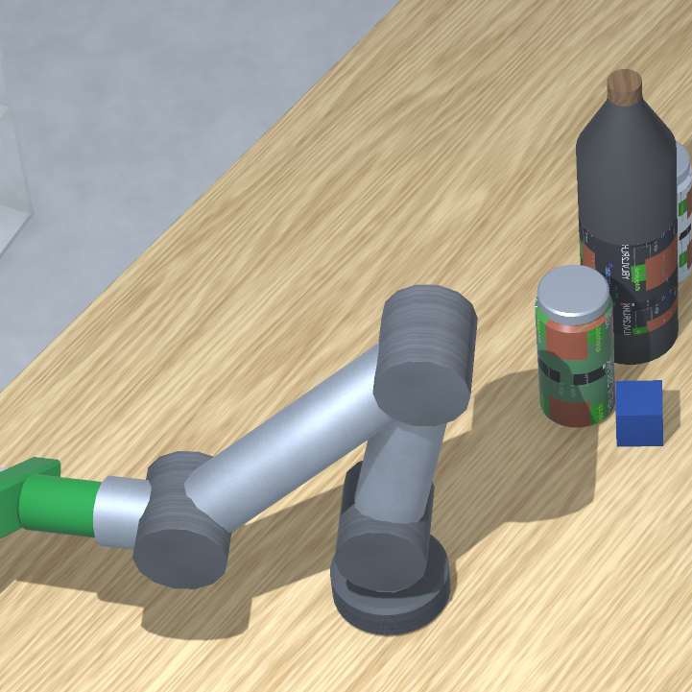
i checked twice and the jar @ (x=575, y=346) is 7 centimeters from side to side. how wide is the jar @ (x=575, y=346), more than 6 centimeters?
Yes.

